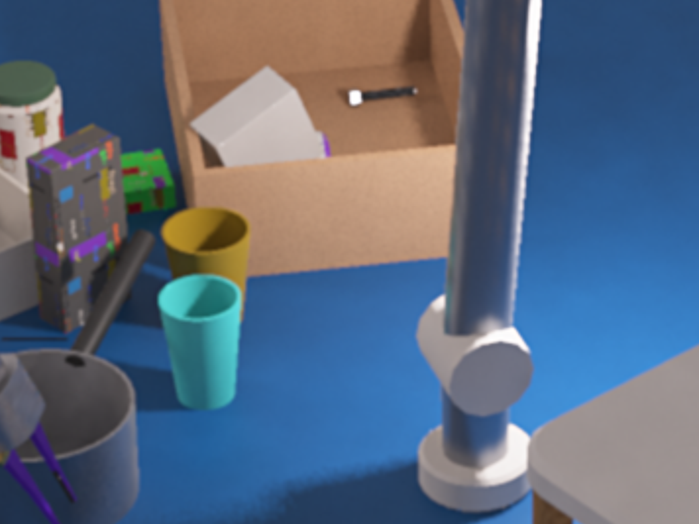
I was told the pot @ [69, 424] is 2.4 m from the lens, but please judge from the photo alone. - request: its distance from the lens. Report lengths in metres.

3.03

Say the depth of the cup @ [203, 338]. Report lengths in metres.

3.02

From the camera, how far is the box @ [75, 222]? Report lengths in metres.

3.14

